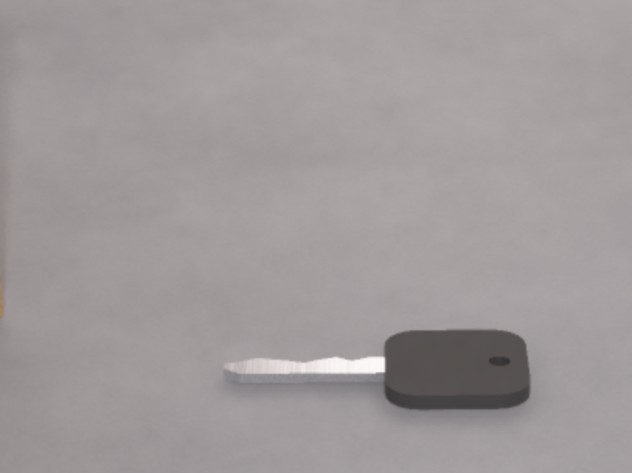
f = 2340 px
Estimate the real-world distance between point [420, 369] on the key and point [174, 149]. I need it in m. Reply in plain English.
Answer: As the crow flies, point [420, 369] on the key to point [174, 149] is 0.128 m.
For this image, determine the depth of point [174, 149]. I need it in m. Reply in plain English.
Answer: Relative to the camera, point [174, 149] sits at a depth of 0.536 m.
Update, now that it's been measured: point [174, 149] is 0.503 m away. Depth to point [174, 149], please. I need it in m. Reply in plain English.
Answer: The range from the camera to point [174, 149] is 0.503 m.
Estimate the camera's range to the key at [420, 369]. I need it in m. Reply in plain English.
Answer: The camera depth at the key at [420, 369] is 0.401 m.
